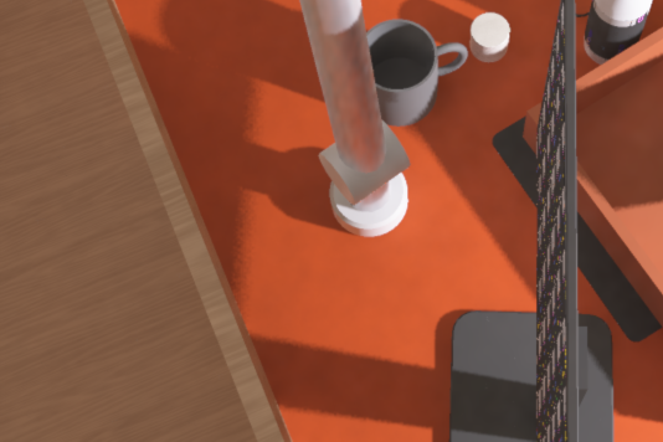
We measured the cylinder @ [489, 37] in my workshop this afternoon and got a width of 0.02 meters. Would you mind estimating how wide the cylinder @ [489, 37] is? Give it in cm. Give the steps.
Actual span = 2.0 cm (as stated)
Answer: 2.0 cm
